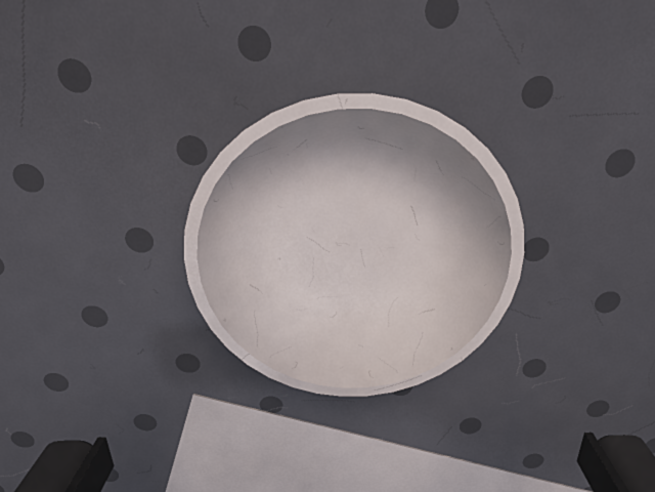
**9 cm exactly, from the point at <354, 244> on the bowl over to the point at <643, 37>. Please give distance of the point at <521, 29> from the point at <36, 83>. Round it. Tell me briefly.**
Straight line: 12 cm.

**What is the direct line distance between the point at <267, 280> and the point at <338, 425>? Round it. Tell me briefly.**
I get 7 cm.

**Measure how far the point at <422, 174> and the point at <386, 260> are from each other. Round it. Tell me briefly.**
Straight line: 3 cm.

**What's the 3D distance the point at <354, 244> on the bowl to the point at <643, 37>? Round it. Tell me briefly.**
It's 9 cm.

